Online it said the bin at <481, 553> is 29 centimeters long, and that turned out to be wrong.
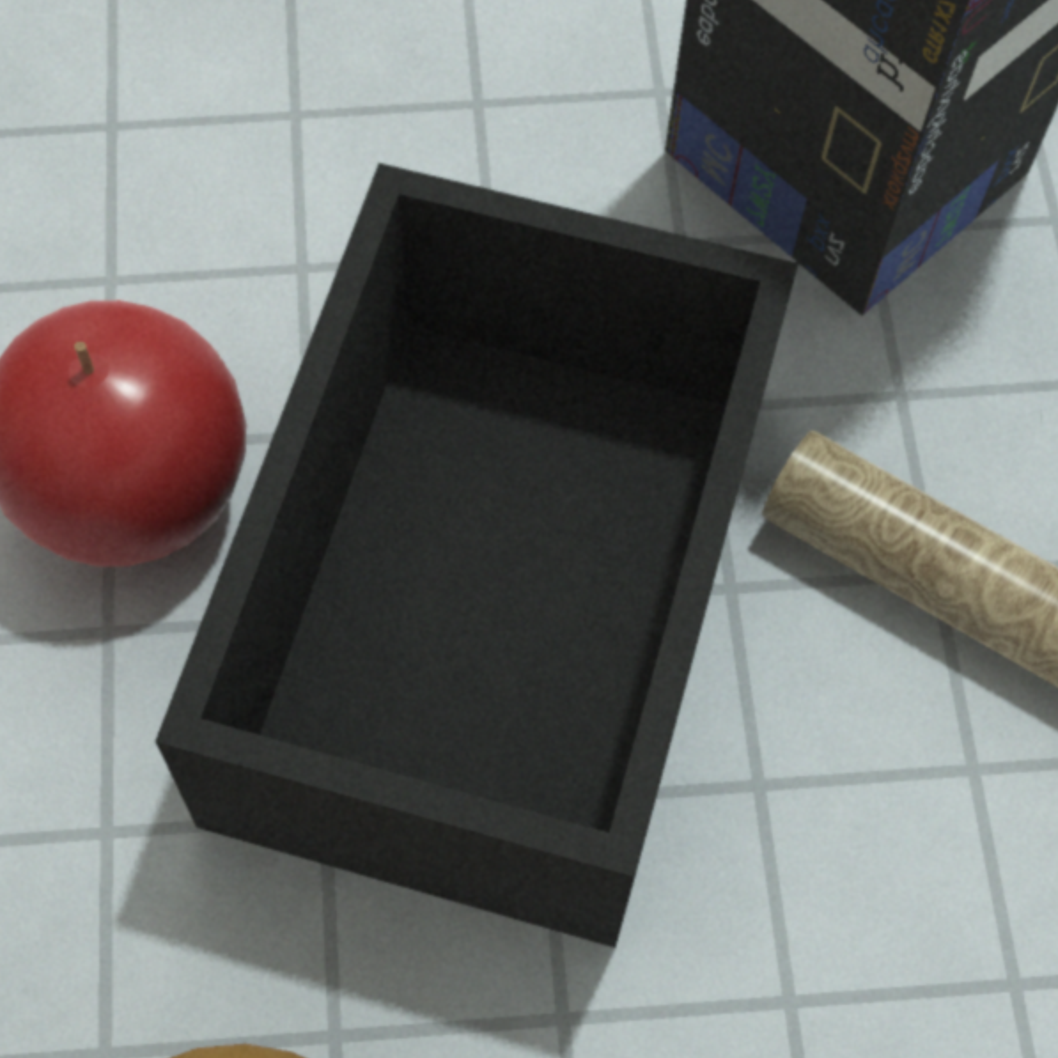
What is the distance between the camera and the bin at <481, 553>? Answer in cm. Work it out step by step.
Actual size ≈ 16.4 cm
Opposite edges: (376, 878), (556, 205)
Size in the image = sqrt((556 - 376)^2 + (878 - 205)^2) = 697 px
Focal length ≈ 1850 px
Distance from the camera = focal length * actual size / size in the image = 1850 * 16.4 / 697 = 43.5 cm
